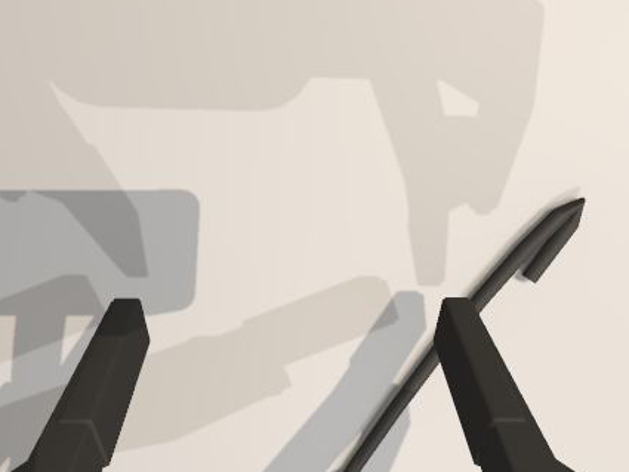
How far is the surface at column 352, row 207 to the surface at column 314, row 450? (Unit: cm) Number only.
8.8
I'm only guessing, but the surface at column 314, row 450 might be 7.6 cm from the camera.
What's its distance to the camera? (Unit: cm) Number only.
16.6
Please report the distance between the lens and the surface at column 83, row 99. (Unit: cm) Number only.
13
